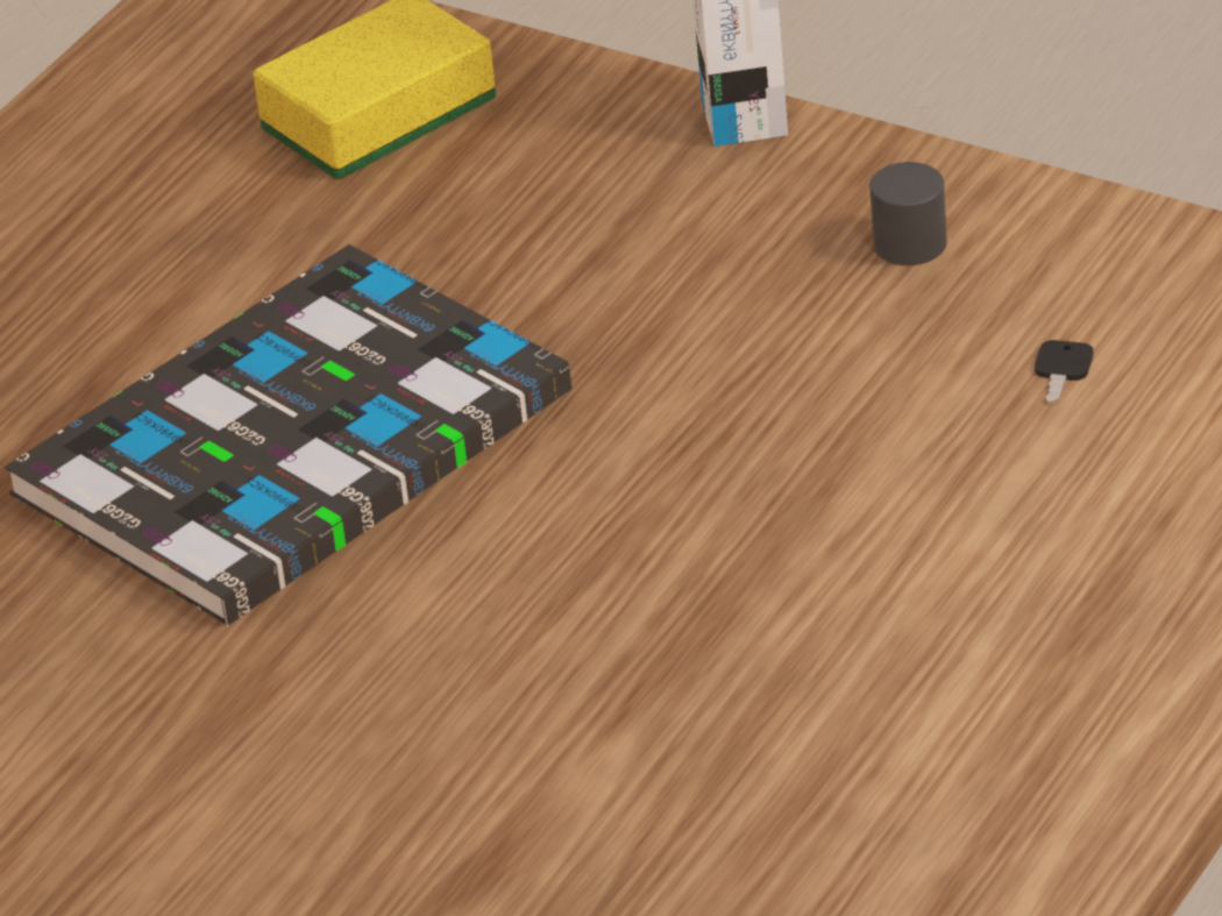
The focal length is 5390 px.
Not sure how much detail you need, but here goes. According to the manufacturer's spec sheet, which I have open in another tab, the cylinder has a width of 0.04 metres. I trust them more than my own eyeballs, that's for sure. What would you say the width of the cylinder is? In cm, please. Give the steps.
True size = 4.0 cm, as given
There's nothing to calculate: the width is 4.0 cm.
